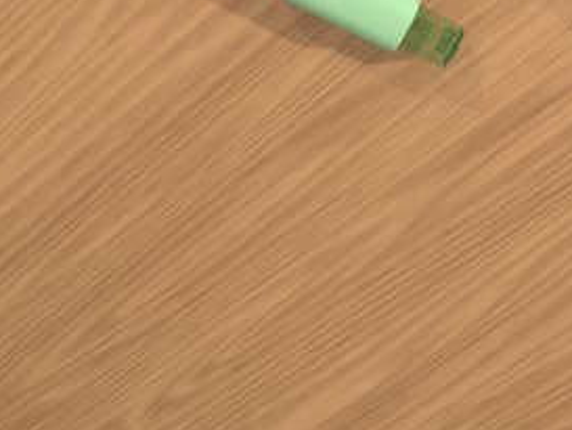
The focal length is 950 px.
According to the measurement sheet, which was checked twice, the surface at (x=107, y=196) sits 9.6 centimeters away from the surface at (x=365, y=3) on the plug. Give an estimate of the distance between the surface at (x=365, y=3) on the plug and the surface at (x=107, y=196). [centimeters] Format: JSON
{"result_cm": 9.6}

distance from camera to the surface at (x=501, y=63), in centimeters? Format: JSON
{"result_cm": 24.1}

